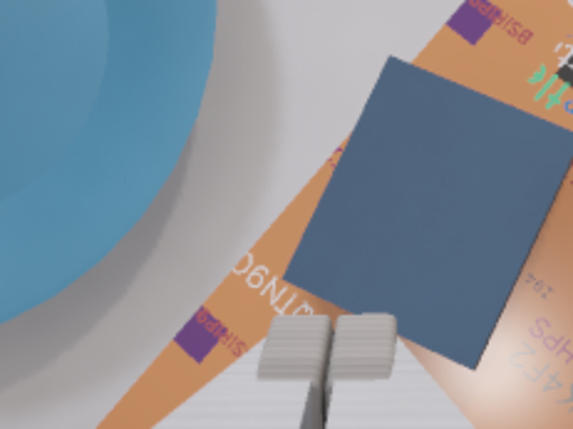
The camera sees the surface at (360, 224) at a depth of 22 centimetres.
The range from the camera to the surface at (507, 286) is 21 centimetres.
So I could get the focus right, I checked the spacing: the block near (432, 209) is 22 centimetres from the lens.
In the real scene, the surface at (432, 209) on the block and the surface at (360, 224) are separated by 2 centimetres, point to point.
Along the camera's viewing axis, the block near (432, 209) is 22 centimetres out.
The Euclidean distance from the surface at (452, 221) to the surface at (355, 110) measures 7 centimetres.
